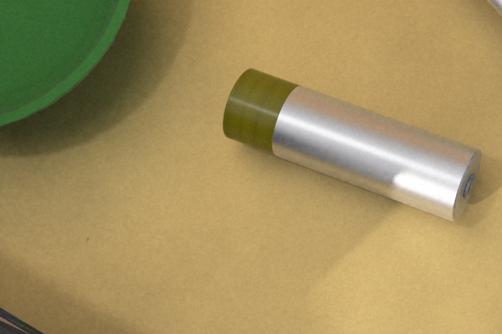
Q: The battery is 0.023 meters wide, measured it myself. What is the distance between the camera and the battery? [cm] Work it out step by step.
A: Physical size ≈ 2.3 cm (your figure)
Opposite edges: (338, 178), (364, 108)
Size in the image = sqrt((364 - 338)^2 + (178 - 108)^2) = 75 px
Focal length ≈ 1450 px
Distance from the camera = focal length * physical size / size in the image = 1450 * 2.3 / 75 = 44.5 cm
